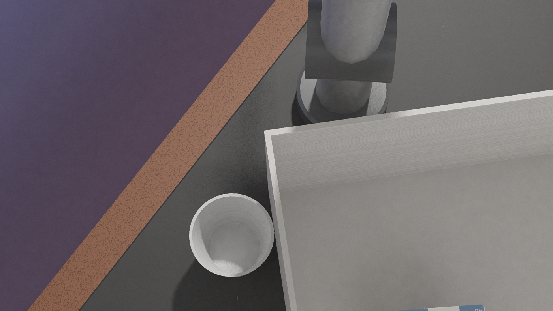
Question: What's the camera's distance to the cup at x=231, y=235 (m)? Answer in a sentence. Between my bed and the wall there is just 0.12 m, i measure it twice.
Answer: It's roughly 1.2 m from the lens.

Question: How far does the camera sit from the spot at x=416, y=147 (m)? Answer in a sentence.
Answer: The depth is 1.12 m.

